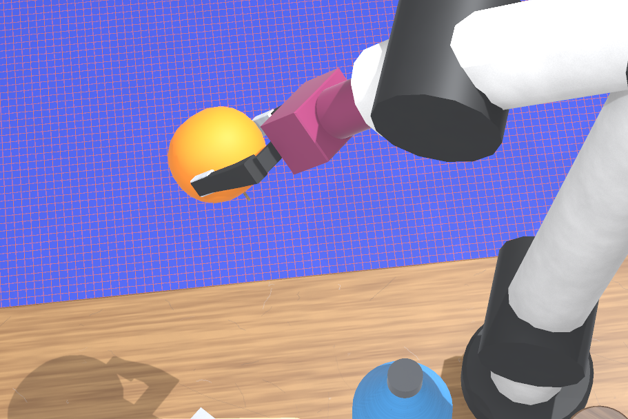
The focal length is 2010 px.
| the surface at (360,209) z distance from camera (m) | 2.8 |
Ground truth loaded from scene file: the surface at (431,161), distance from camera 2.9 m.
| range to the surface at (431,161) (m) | 2.9 |
